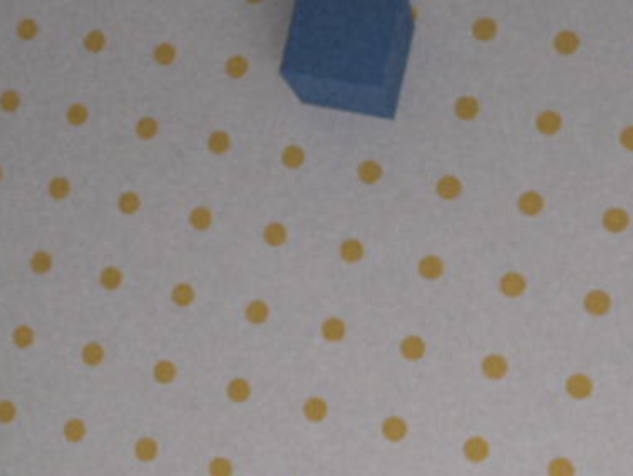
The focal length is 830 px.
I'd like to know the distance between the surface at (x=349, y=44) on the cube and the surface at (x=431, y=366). 12.6 cm
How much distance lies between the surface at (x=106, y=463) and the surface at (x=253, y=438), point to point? 6.4 cm
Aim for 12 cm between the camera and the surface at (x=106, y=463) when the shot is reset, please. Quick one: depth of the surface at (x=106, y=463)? 34.7 cm
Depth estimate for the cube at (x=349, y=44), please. 30.9 cm
